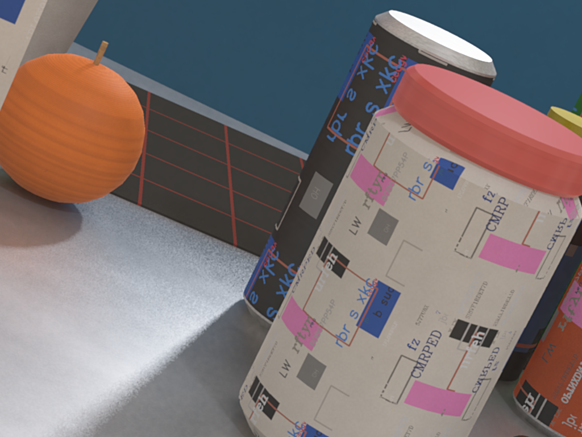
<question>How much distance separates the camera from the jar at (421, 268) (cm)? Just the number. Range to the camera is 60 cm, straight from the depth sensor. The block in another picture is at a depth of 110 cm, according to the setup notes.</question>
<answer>60</answer>
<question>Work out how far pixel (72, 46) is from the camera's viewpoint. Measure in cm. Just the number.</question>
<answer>107</answer>
